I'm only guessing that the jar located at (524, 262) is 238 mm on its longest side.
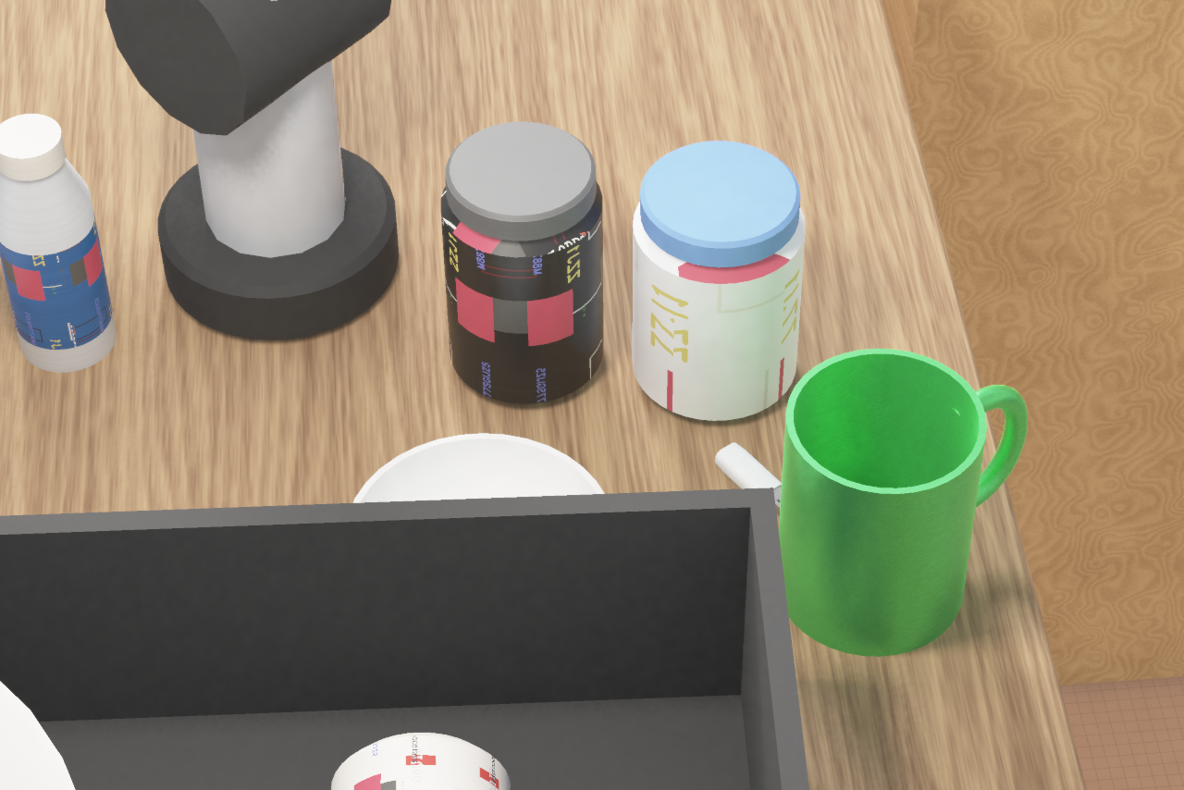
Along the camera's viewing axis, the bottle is 1212 mm out.
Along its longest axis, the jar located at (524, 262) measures 129 mm.
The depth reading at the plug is 1206 mm.
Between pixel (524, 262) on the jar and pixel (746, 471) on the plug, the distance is 137 mm.
